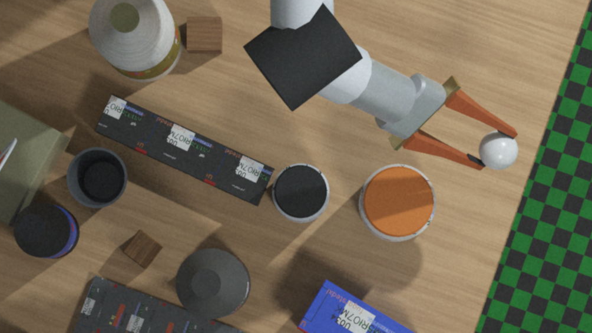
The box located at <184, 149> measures 0.05 meters across.
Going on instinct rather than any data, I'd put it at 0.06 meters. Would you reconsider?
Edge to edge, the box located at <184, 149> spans 0.05 meters.
